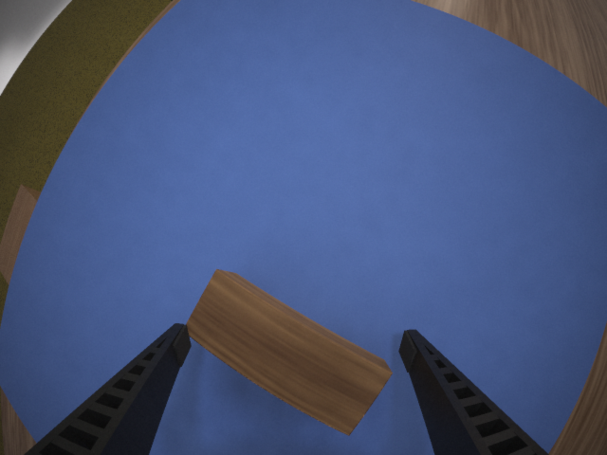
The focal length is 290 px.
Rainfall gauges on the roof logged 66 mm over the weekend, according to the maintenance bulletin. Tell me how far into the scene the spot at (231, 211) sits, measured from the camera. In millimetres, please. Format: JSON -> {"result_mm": 153}
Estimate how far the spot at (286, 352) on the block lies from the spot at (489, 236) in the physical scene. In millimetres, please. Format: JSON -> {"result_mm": 117}
